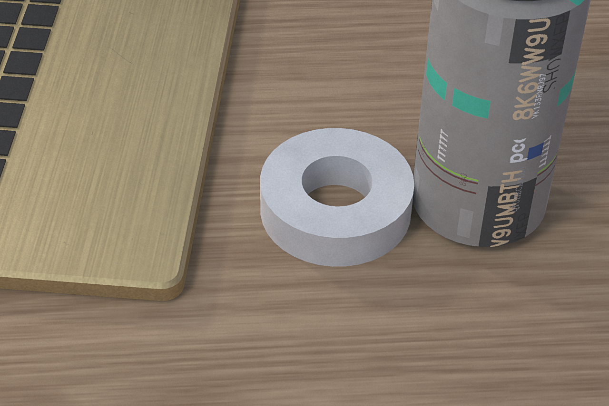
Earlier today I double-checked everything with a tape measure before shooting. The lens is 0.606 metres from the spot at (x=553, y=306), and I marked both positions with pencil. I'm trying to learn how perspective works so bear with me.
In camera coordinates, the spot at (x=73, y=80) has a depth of 0.688 metres.
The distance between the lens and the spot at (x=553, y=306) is 0.606 metres.
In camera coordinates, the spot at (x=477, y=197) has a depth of 0.599 metres.
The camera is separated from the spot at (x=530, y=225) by 0.622 metres.
